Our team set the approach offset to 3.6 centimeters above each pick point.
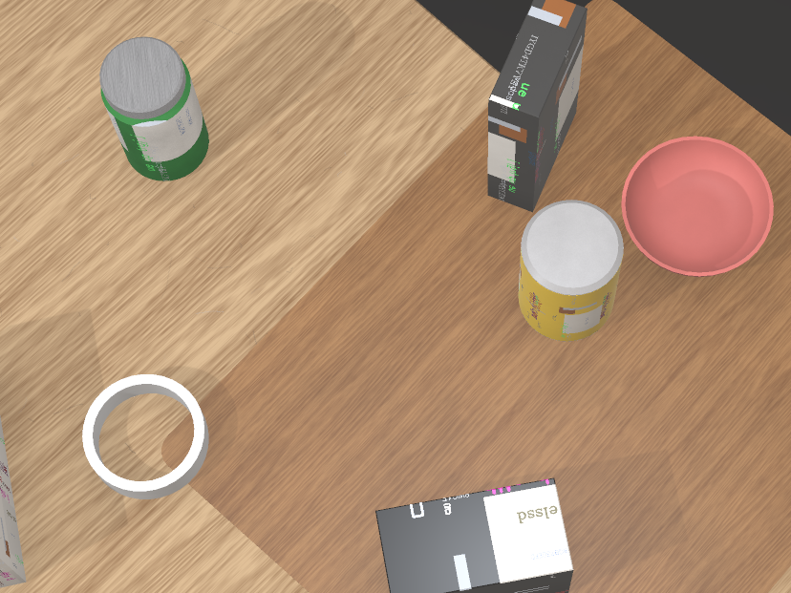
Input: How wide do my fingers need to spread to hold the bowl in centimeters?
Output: around 11 centimeters
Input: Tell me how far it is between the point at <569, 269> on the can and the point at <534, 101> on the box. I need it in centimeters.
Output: around 12 centimeters
